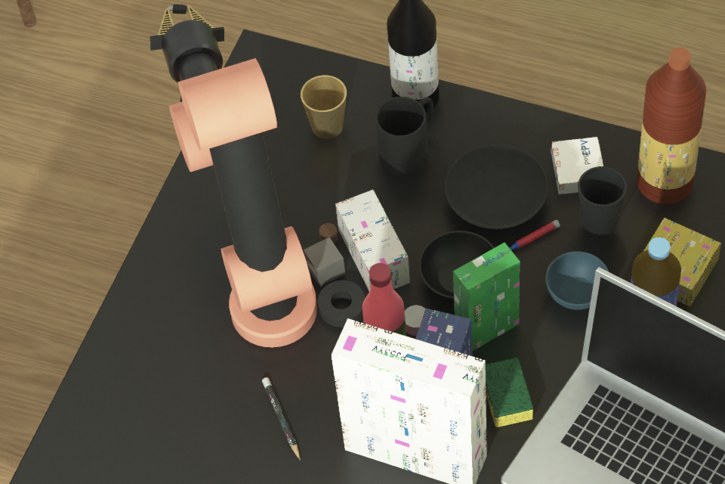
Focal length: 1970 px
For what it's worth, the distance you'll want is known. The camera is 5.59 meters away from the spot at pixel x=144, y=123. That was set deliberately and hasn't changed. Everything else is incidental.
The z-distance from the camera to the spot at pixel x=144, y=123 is 5.59 meters.
